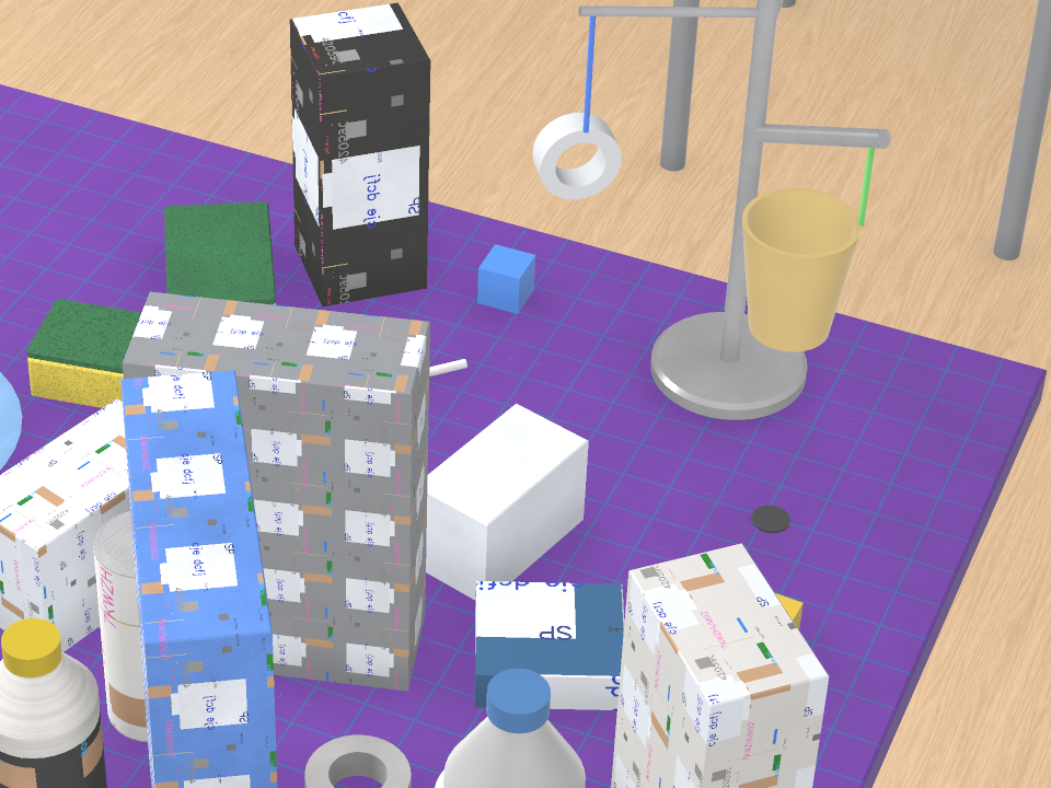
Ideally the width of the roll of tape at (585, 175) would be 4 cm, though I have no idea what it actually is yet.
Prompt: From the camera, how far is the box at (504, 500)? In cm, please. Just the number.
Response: 159

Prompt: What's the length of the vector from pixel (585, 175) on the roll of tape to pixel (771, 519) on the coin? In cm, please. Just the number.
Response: 24

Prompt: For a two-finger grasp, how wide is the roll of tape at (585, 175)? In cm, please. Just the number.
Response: 5

